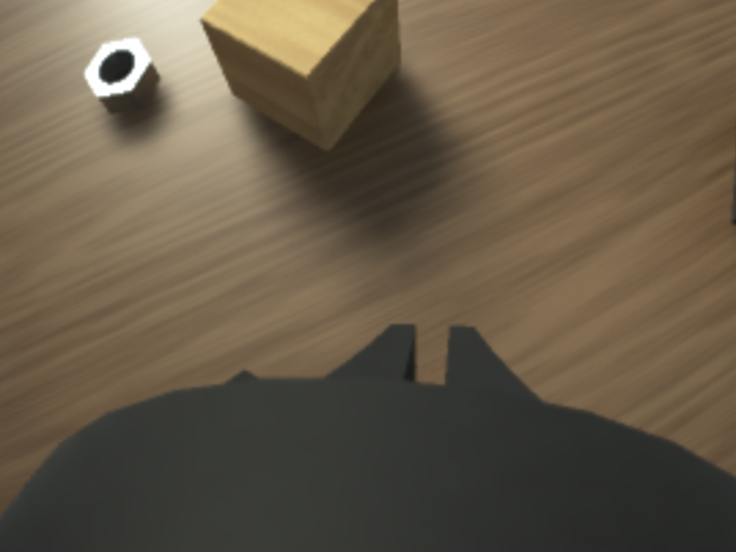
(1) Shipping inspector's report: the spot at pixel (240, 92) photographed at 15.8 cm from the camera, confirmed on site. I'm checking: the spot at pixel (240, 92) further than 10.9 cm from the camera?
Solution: Yes
